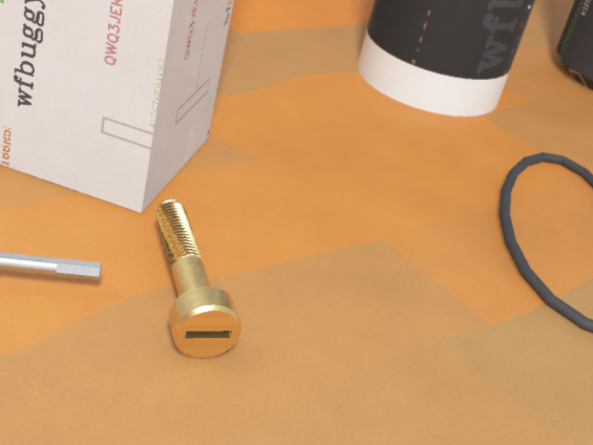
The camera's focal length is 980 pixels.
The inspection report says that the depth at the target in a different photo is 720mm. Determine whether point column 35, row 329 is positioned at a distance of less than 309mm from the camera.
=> Yes
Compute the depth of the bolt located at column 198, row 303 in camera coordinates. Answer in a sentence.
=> Measured from the camera, the bolt located at column 198, row 303 is 210mm away.
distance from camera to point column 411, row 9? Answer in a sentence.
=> The camera sees point column 411, row 9 at a depth of 349mm.
